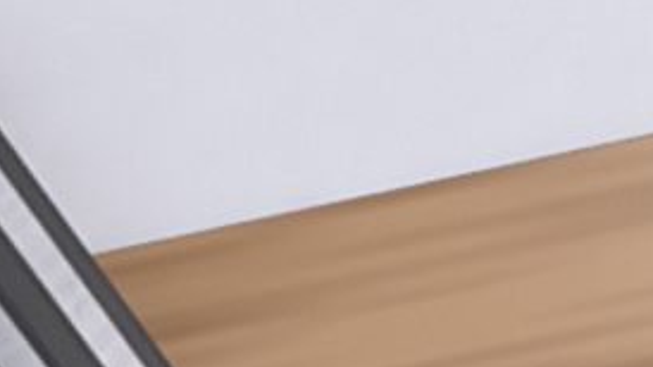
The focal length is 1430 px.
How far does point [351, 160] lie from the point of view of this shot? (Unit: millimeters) Roughly 167 mm.
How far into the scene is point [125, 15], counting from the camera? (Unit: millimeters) Looks like 160 mm.
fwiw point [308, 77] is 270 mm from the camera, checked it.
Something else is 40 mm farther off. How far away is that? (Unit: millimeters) It works out to 310 mm.
